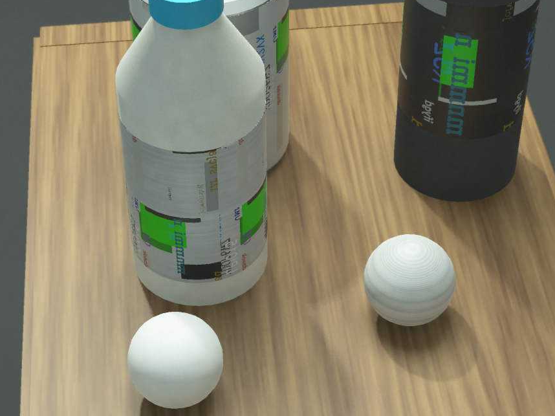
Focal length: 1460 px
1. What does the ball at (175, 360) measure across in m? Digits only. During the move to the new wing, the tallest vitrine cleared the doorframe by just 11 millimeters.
0.039
